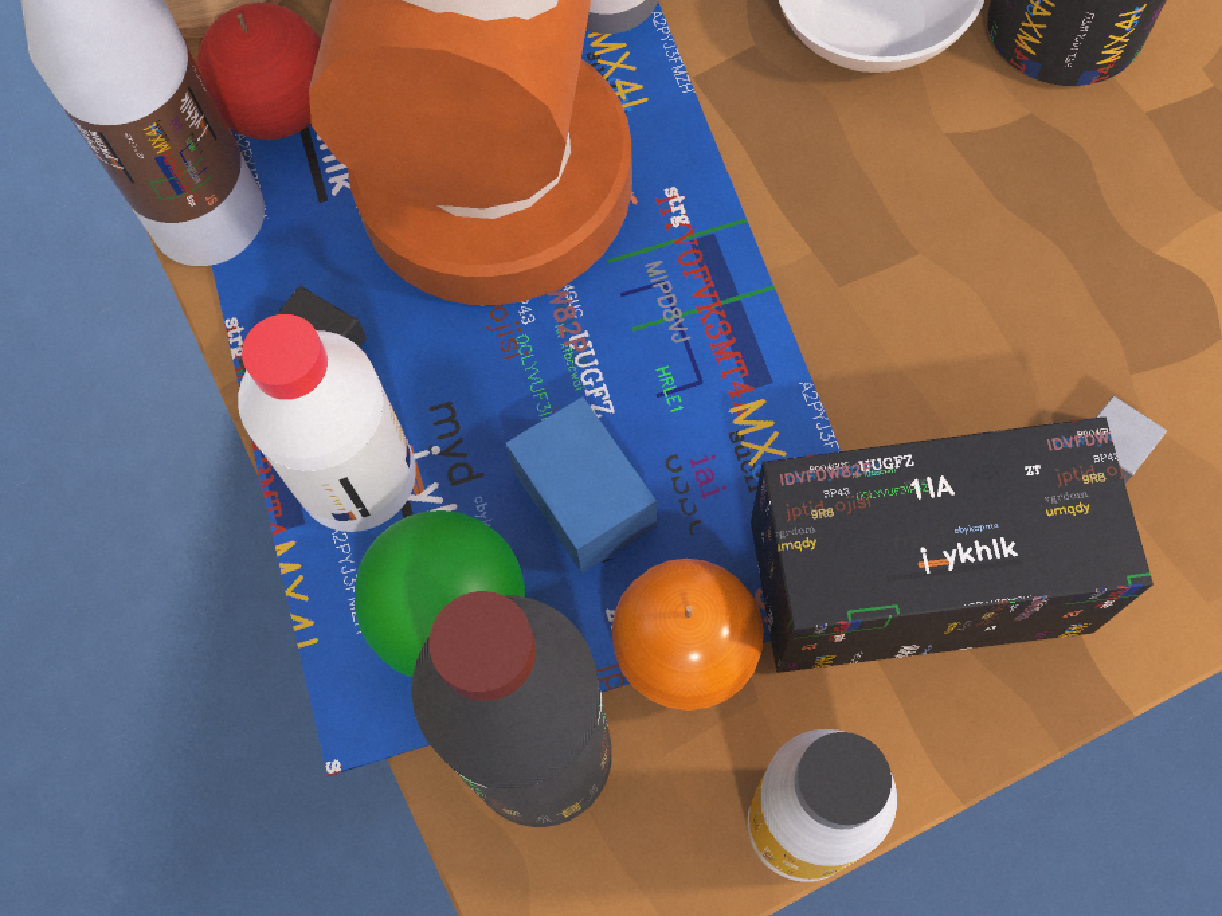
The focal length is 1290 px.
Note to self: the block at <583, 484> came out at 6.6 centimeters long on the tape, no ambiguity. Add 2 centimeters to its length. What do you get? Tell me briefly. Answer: Going by the figure you gave, it's 8.6 centimeters.
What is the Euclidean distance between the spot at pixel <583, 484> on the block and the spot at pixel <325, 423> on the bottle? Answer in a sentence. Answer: In the real scene, the spot at pixel <583, 484> on the block and the spot at pixel <325, 423> on the bottle are separated by 11.8 centimeters, point to point.
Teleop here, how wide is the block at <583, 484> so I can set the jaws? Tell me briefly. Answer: For the block at <583, 484>, the width is 4.3 centimeters.
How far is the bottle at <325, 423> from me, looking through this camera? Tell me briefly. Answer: The scene depth at the bottle at <325, 423> is 50.9 centimeters.
